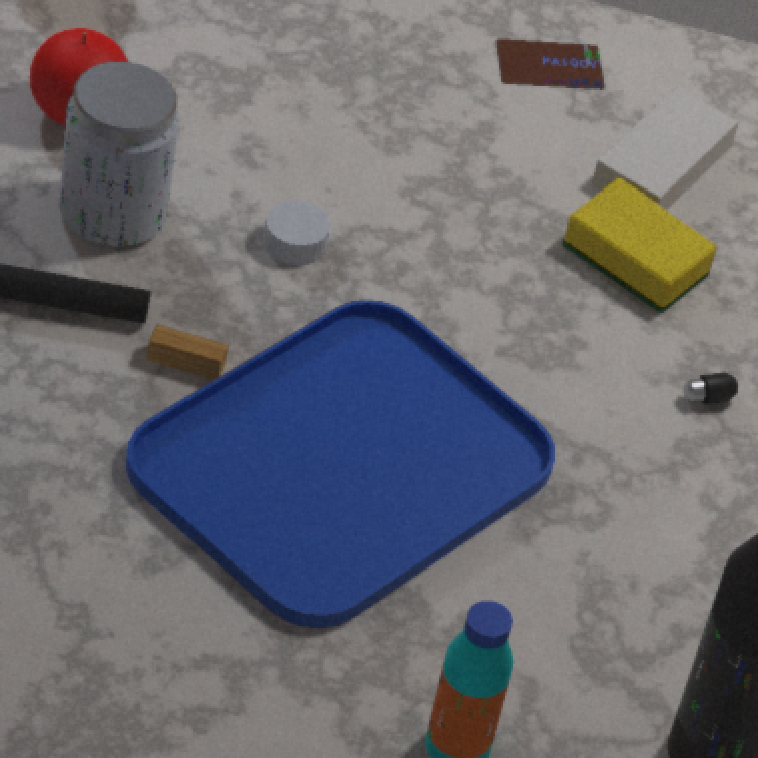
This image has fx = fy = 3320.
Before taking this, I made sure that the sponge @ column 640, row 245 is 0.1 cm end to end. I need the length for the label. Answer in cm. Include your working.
0.1 cm can't be right, so I'll go by the picture.
Distance ~ 257.0 cm
Edge pixels: (581, 205), (696, 284)
Size in the image = sqrt((696 - 581)**2 + (284 - 205)**2) = 140 px
Actual size = distance * size in the image / focal length = 257.0 * 140 / 3320 = 10.8 cm
